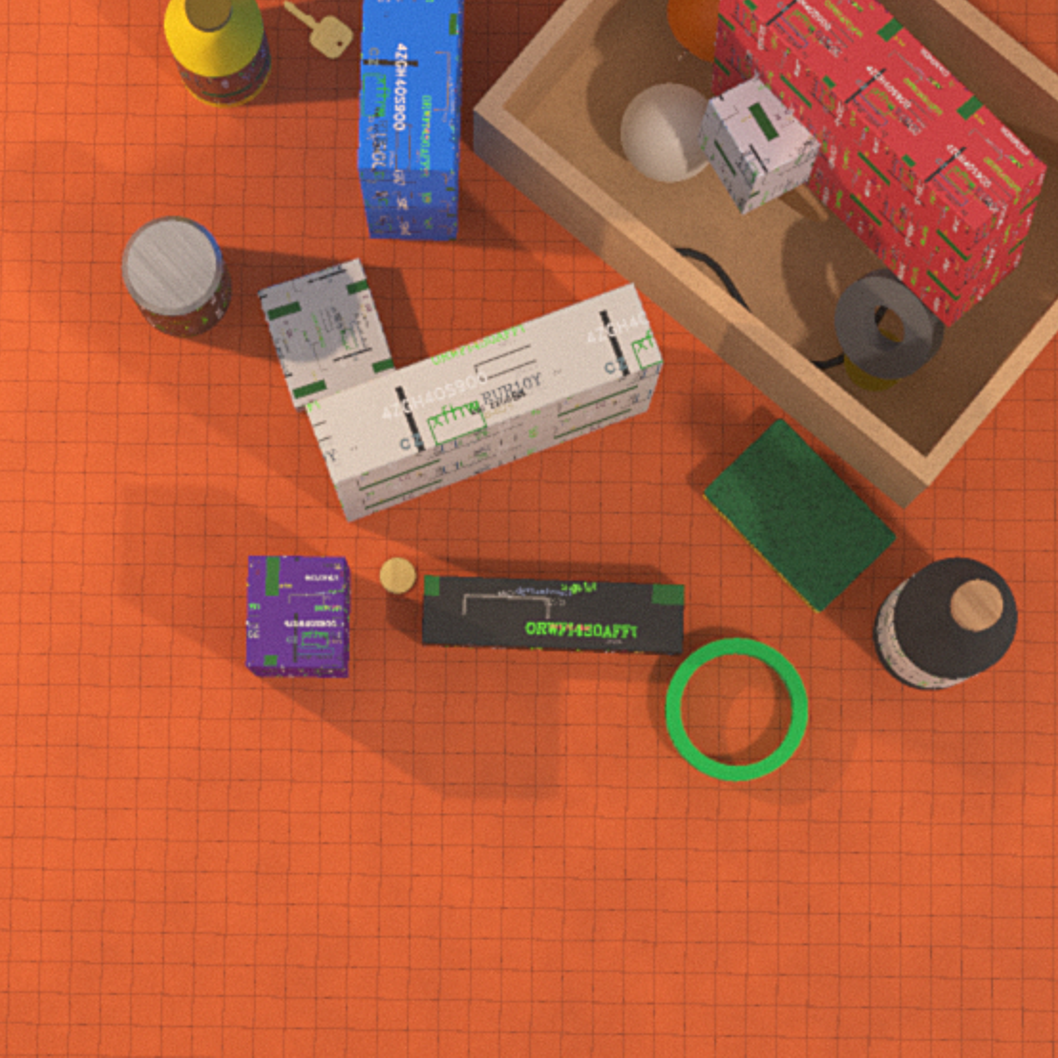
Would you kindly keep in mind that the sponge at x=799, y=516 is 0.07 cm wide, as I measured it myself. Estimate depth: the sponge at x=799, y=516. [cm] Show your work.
0.07 cm can't be right, so I'll go by the picture.
Real span ≈ 7.5 cm
Opposite edges: (758, 555), (838, 477)
Span in the image = √((838 − 758)² + (555 − 477)²) = 112 px
Focal length ≈ 4440 px
Distance = focal length × real span ÷ span in the image = 4440 × 7.5 ÷ 112 = 297.3 cm
